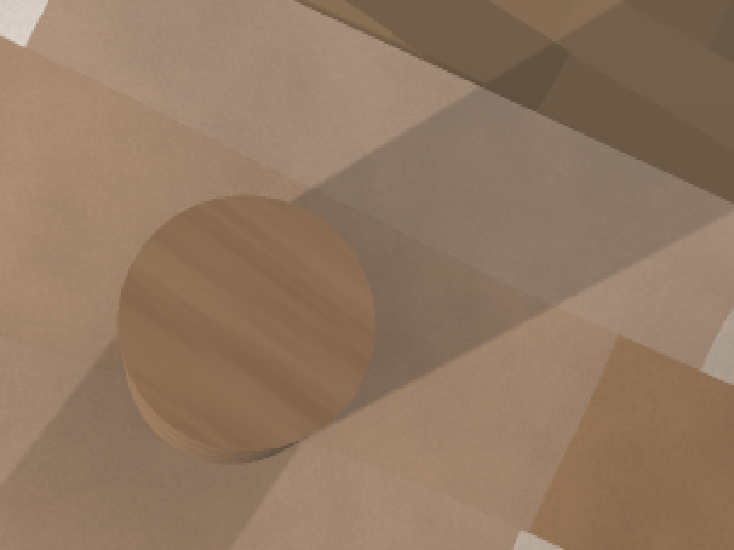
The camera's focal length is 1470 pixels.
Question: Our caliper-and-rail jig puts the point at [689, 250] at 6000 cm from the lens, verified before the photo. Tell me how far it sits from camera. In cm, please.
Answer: It looks closer to 32.3 cm, so I'd double-check that 6000 cm.

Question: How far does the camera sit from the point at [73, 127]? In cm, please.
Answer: 30.8 cm

